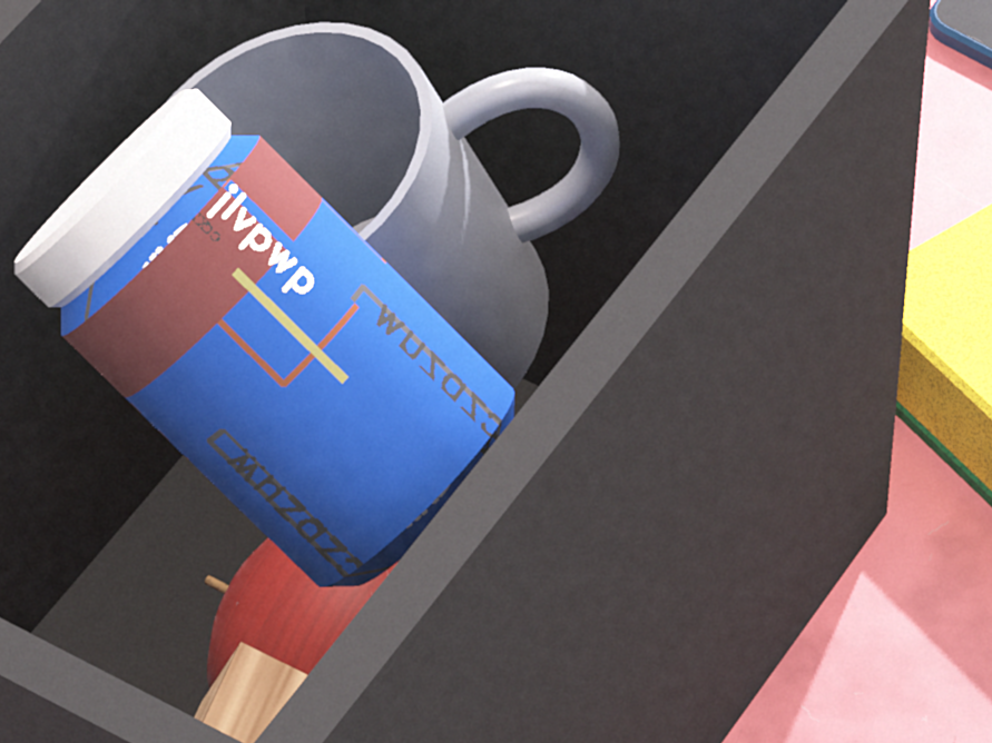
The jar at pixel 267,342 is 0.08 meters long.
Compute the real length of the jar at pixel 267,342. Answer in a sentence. Along its longest axis, the jar at pixel 267,342 measures 0.08 meters.
